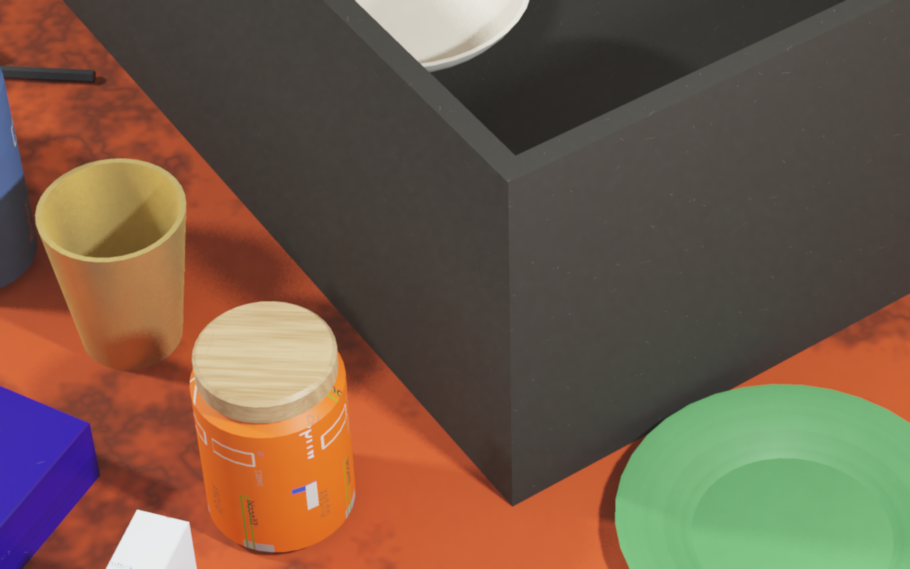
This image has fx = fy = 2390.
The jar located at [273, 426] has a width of 72 millimeters.
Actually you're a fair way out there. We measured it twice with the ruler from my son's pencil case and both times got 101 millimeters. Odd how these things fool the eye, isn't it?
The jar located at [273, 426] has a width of 101 millimeters.
